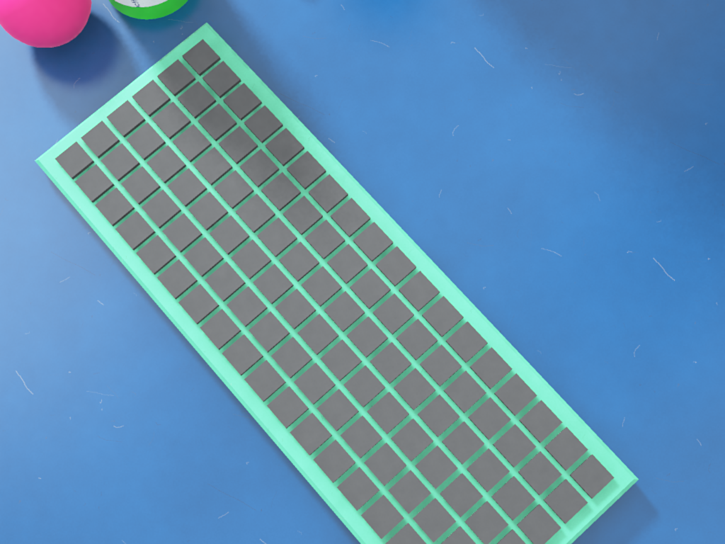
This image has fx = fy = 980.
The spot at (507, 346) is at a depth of 527 millimetres.
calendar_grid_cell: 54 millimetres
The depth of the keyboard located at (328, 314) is 533 millimetres.
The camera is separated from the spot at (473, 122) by 574 millimetres.
